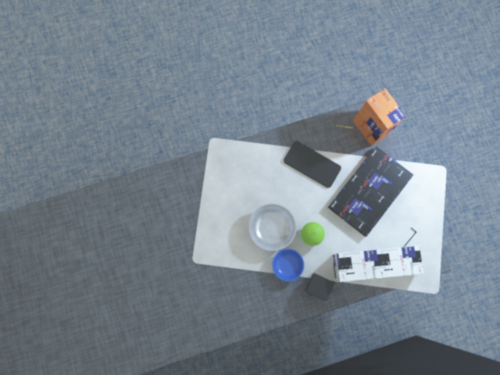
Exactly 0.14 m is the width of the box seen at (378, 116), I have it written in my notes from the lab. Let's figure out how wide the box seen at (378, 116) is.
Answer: 0.14 m
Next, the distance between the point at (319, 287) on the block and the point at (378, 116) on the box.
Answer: 0.62 m
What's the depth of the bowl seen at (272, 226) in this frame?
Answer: 1.9 m
